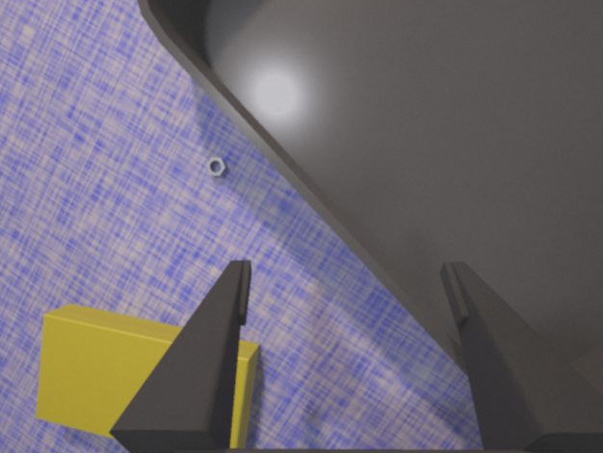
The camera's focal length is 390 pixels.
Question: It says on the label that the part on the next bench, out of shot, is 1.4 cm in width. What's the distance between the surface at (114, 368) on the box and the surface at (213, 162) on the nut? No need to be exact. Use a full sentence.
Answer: The straight-line distance between the surface at (114, 368) on the box and the surface at (213, 162) on the nut is 13 cm.

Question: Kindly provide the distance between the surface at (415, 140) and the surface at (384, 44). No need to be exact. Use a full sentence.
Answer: Going straight from the surface at (415, 140) to the surface at (384, 44) covers 5 cm.

